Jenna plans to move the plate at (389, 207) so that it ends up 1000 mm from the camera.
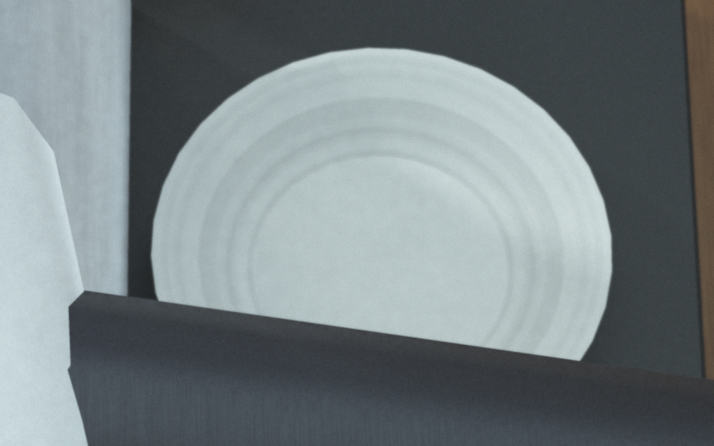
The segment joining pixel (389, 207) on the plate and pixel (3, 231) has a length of 492 mm.
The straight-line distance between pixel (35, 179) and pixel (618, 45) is 535 mm.
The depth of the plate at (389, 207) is 940 mm.
